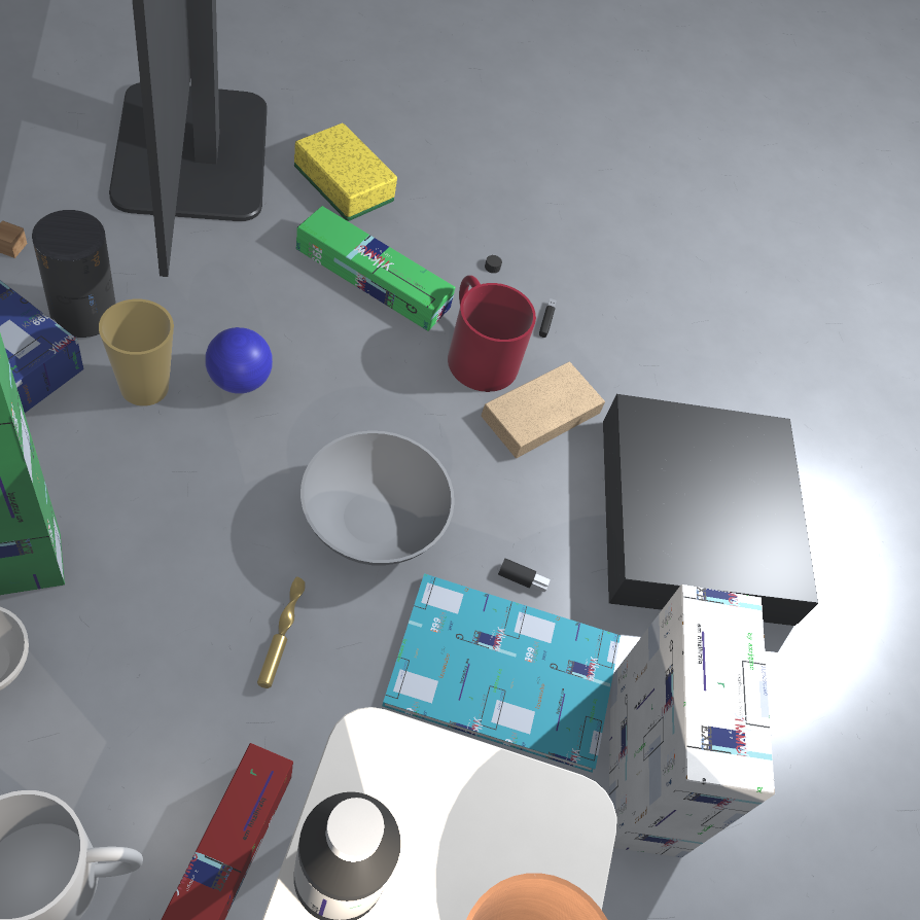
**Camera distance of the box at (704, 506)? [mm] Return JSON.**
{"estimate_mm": 1044}

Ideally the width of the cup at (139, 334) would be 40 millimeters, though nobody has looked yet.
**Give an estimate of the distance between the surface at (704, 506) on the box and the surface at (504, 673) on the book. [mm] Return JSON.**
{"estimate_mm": 263}

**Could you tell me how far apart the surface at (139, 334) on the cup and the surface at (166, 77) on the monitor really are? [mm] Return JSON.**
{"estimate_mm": 249}

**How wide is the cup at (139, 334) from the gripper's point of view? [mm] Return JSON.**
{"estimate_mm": 62}

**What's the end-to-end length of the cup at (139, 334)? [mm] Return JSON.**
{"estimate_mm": 104}

